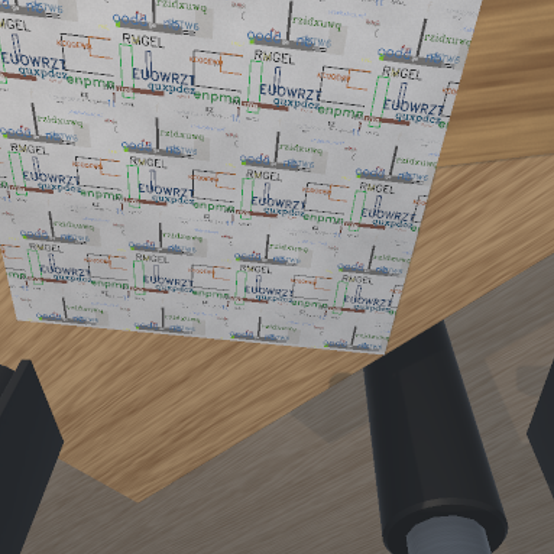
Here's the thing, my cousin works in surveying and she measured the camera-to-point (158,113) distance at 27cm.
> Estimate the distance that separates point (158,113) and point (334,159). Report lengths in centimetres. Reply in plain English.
The distance from point (158,113) to point (334,159) is 9cm.
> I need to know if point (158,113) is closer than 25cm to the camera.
no
